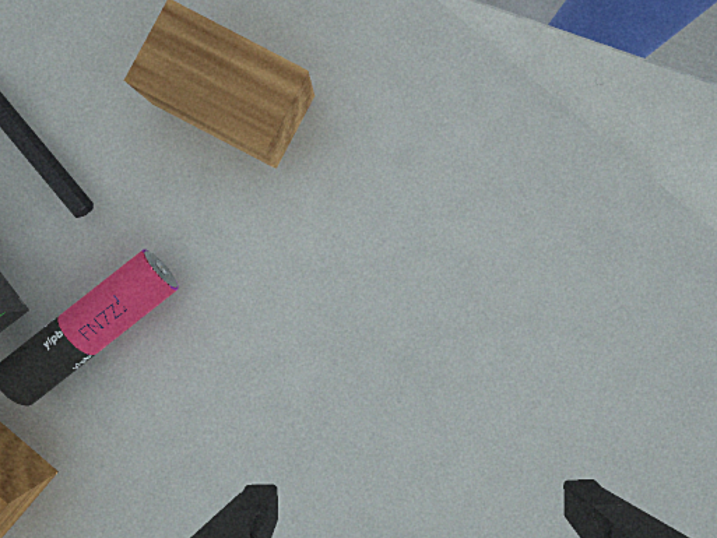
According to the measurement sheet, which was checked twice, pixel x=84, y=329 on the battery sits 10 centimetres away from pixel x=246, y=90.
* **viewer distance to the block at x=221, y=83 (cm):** 21
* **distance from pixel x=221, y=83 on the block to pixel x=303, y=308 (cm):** 9
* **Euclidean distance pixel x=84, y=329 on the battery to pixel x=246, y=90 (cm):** 10
